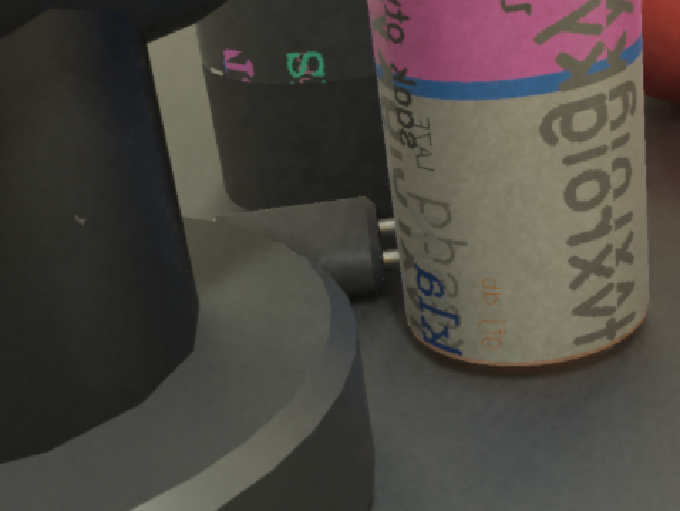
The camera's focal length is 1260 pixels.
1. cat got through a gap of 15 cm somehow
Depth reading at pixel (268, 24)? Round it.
Maybe 33 cm.
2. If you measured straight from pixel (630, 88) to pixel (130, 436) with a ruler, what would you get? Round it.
That's roughly 12 cm.
